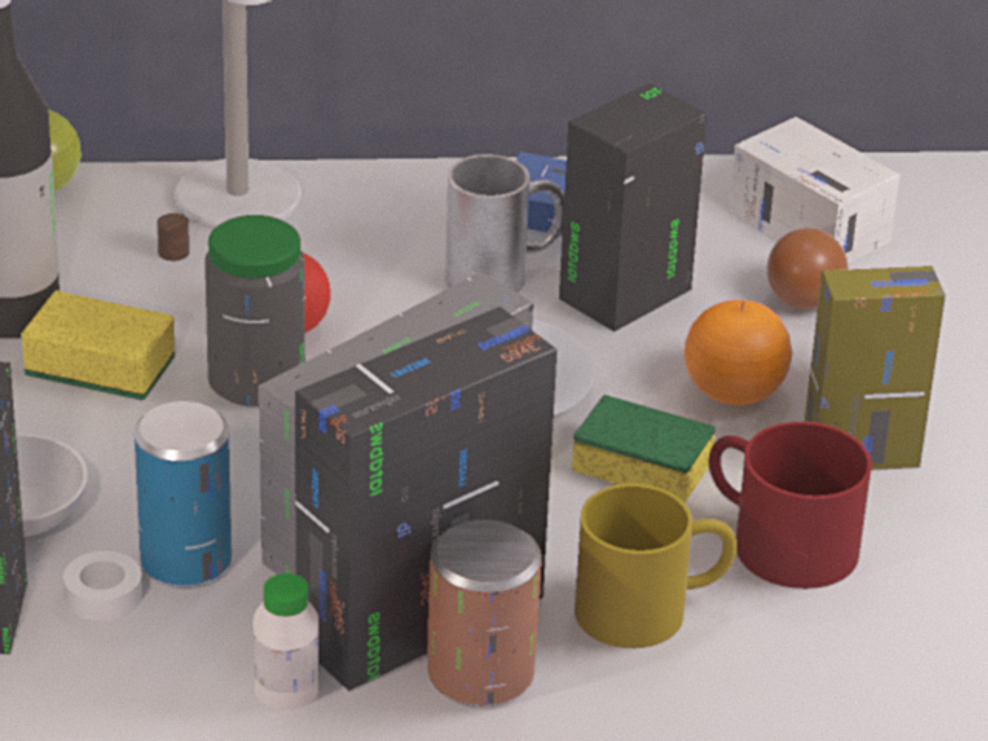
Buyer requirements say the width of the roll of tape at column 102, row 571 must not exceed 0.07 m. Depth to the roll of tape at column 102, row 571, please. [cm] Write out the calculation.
Real size ≈ 5.4 cm
Opposite edges: (64, 585), (141, 585)
Apparent size = 141 − 64 = 77 px
Focal length ≈ 2940 px
Depth = focal length × real size / apparent size = 2940 × 5.4 / 77 = 206.2 cm
